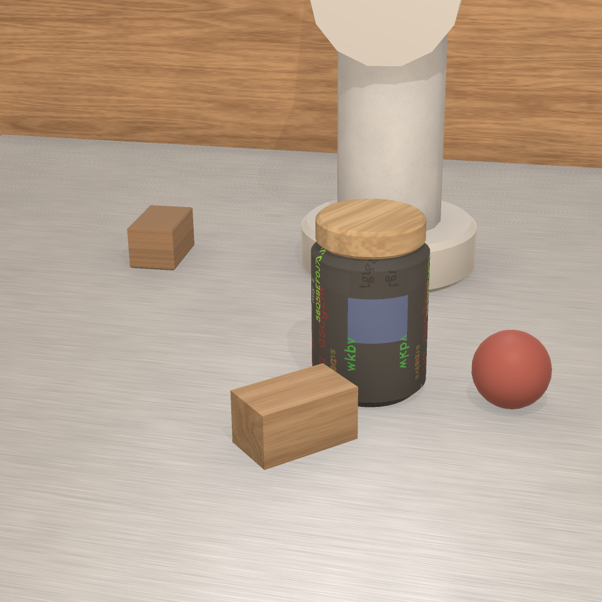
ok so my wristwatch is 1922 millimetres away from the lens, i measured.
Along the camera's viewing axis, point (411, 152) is 747 millimetres out.
